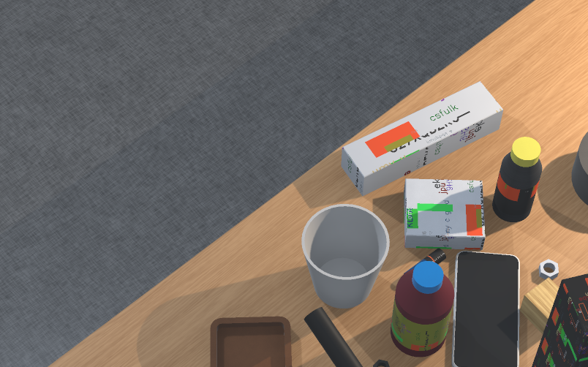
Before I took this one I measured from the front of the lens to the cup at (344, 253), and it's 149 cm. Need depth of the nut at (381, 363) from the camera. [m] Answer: 1.43
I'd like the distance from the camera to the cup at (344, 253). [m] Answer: 1.49
